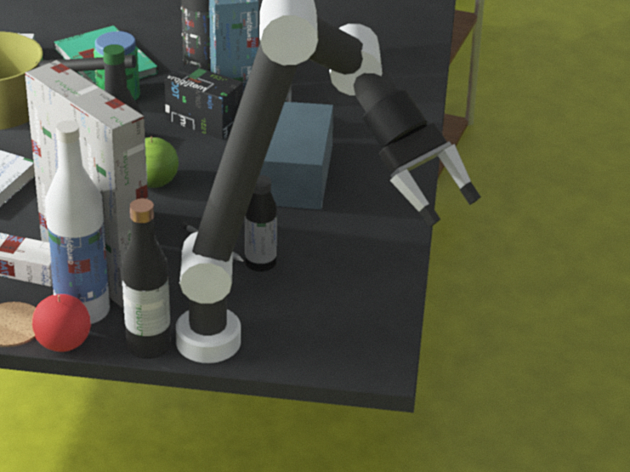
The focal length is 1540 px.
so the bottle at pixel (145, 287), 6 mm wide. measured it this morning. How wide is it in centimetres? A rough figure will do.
6 mm can't be right. It looks like about 6 cm.
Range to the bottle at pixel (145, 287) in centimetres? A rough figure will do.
roughly 201 cm
